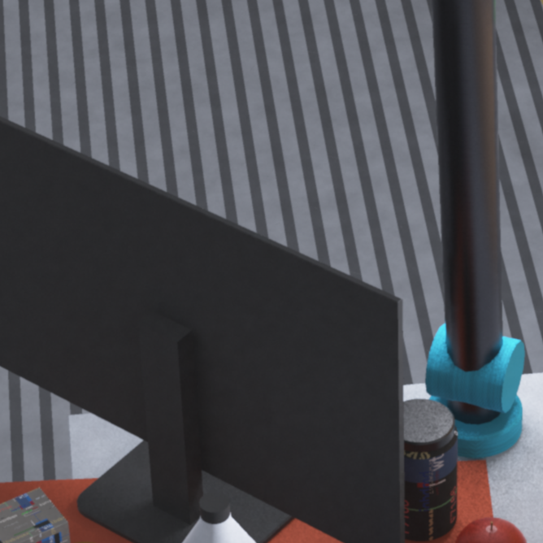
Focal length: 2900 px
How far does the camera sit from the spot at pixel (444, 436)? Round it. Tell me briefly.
Roughly 3.2 m.
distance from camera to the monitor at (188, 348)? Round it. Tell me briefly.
Roughly 3.1 m from the viewpoint.
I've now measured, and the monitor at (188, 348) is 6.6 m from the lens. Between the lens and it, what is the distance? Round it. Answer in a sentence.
It's 6.6 m, as stated.
